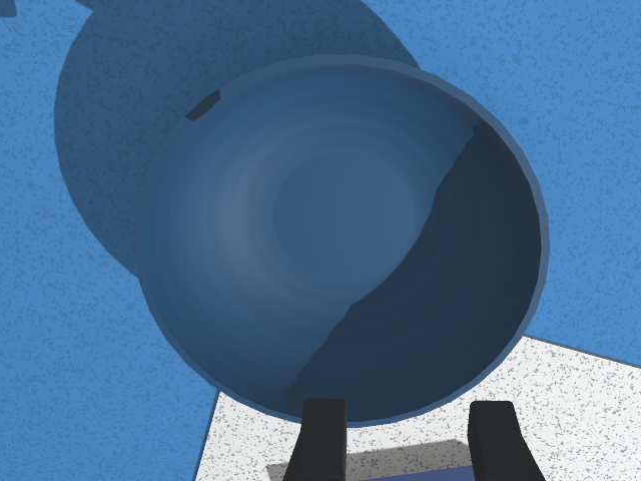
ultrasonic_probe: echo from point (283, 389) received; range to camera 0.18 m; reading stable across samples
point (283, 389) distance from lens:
0.18 m
